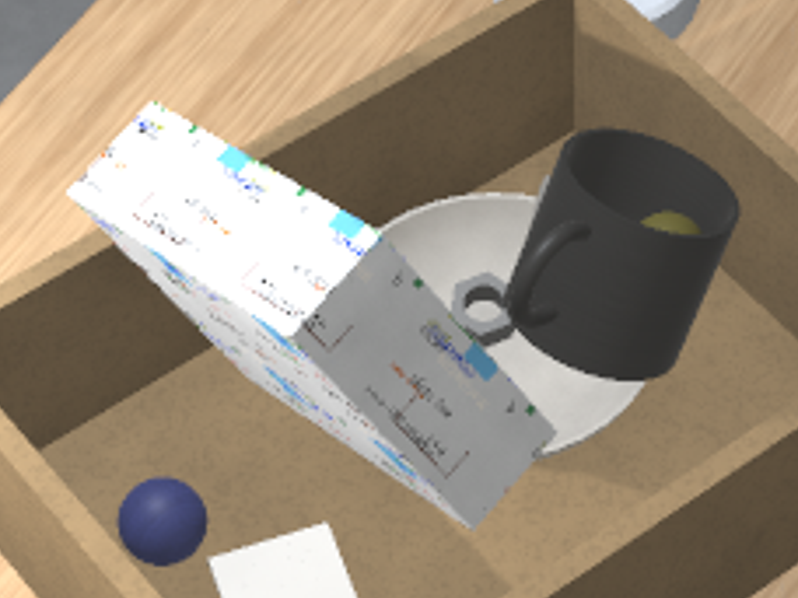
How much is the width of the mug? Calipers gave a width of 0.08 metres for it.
0.08 metres
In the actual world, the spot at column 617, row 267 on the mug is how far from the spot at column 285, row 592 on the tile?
approximately 0.21 metres
